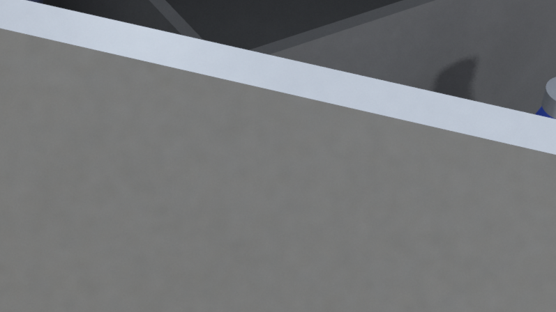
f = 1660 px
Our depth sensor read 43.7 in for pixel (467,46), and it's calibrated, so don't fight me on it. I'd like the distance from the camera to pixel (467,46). 43.7 in
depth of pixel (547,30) about 45.4 in
